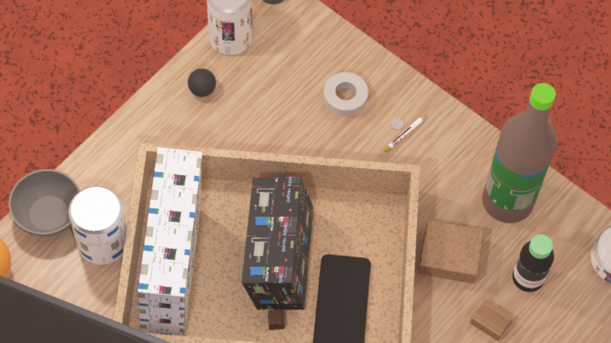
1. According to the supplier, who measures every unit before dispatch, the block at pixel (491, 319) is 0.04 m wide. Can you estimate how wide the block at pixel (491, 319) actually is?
0.04 m, as you mentioned.
